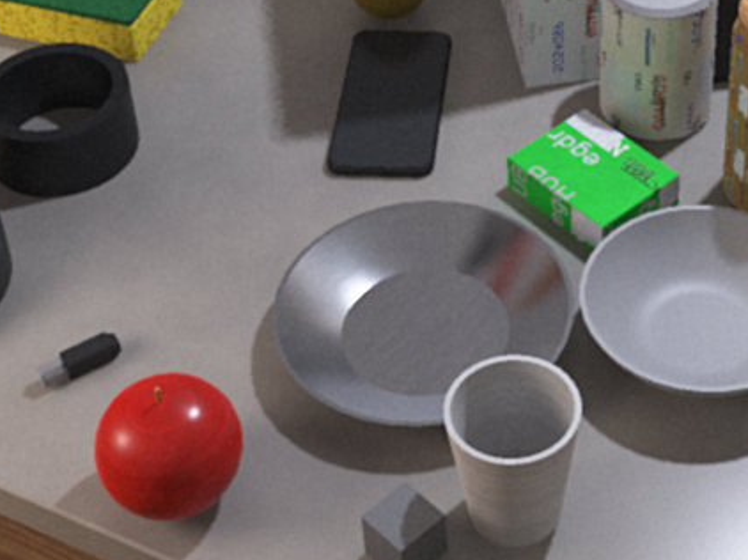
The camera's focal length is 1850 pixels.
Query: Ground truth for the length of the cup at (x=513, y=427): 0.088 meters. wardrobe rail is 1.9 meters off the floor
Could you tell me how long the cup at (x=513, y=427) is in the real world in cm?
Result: 8.8 cm.
